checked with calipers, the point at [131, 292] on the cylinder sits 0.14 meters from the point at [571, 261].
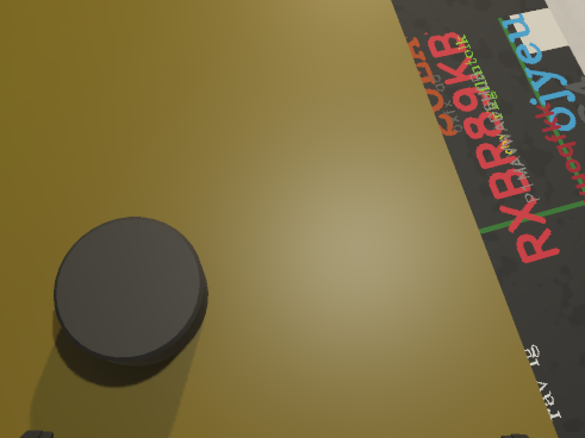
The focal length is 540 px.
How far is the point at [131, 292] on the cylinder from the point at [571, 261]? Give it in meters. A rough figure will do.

0.14 meters

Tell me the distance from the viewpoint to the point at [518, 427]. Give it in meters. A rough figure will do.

0.16 meters

